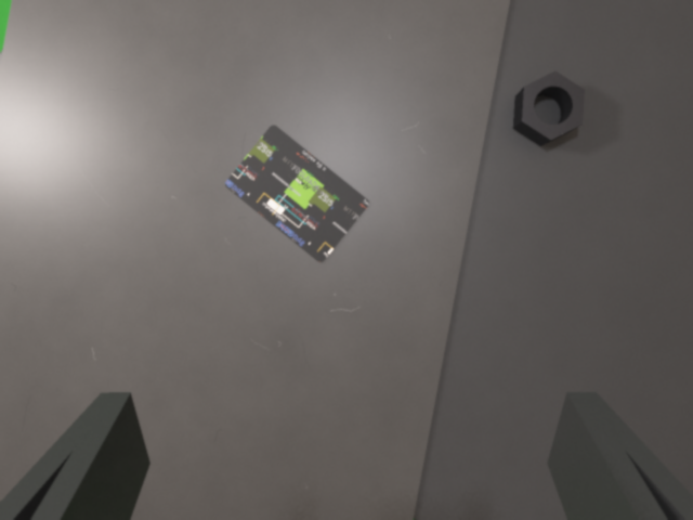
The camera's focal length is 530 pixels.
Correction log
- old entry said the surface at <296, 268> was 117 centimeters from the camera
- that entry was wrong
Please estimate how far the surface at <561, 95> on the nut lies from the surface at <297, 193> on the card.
19 centimeters

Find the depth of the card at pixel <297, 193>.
36 centimeters

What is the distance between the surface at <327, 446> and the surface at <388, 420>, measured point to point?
5 centimeters

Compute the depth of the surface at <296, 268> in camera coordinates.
36 centimeters

